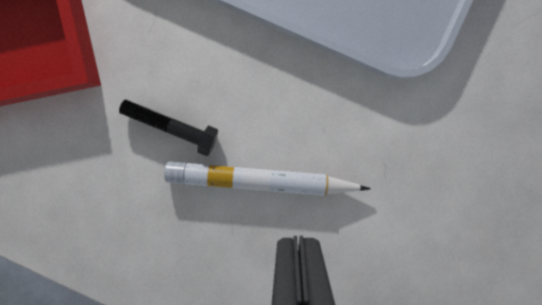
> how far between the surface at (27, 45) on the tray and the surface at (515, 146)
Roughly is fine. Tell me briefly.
31 cm or so.
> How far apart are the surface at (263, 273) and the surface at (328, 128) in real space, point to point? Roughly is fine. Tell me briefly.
About 10 cm.
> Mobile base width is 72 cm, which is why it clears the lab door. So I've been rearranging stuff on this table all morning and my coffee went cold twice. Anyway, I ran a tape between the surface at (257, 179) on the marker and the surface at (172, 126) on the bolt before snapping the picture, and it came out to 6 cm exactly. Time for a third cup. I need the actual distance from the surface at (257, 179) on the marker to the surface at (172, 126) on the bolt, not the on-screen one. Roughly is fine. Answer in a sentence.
It's 6 cm, as stated.
